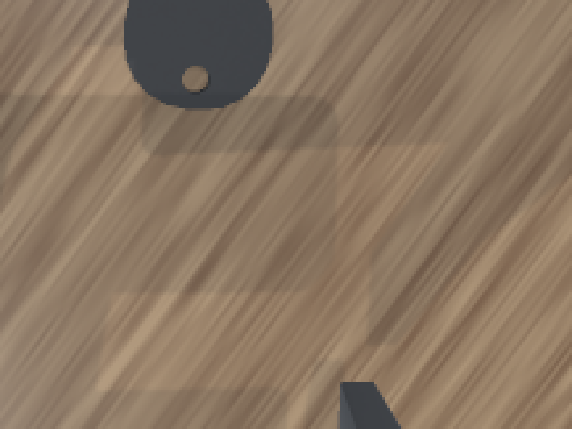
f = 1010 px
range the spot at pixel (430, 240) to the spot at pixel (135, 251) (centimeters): 4.5
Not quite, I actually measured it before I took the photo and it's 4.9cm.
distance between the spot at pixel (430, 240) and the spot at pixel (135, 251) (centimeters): 4.9
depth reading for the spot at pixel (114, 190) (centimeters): 16.1
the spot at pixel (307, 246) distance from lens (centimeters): 16.8
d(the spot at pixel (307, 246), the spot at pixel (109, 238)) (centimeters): 3.2
